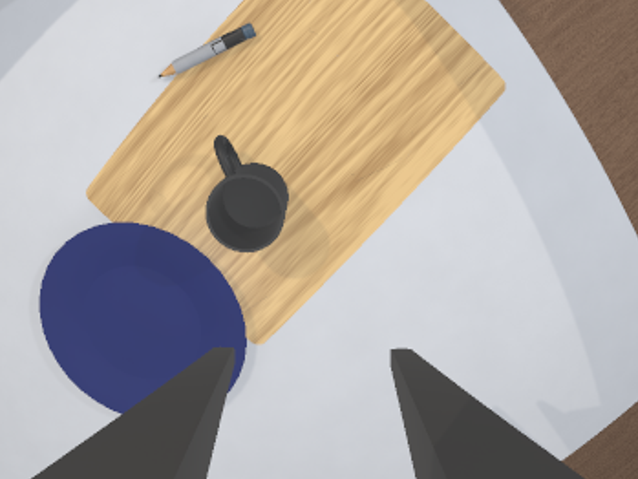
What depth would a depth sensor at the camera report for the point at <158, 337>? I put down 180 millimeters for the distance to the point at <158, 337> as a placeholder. 538 millimeters
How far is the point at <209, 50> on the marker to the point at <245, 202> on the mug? 156 millimeters
